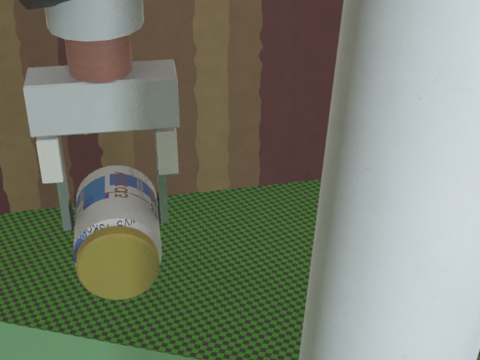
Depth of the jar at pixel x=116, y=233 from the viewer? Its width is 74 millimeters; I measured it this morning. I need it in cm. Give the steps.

Real span = 7.4 cm, as given
Edge pixels: (74, 232), (159, 232)
Span in the image = 159 - 74 = 85 px
Focal length ≈ 780 px
Distance = focal length * real span / span in the image = 780 * 7.4 / 85 = 67.9 cm
